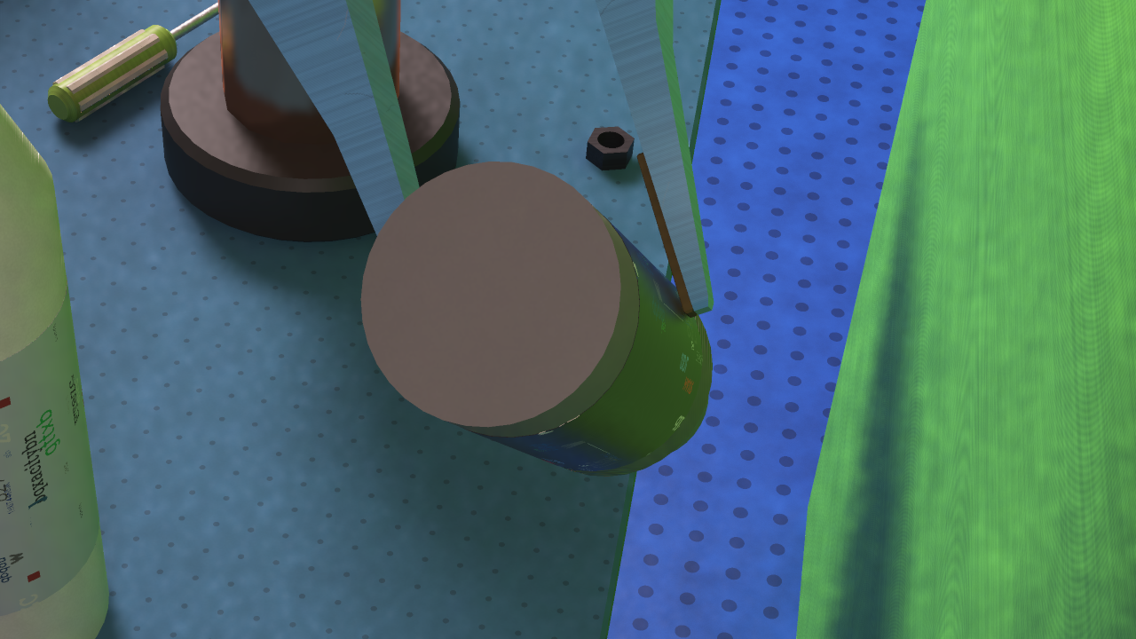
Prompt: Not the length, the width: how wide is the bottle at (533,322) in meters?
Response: Approx. 0.044 metres

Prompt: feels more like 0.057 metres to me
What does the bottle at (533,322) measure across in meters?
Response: Approx. 0.044 metres

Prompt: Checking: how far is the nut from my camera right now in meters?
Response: Approx. 0.894 metres

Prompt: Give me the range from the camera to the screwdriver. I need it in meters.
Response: Approx. 0.901 metres

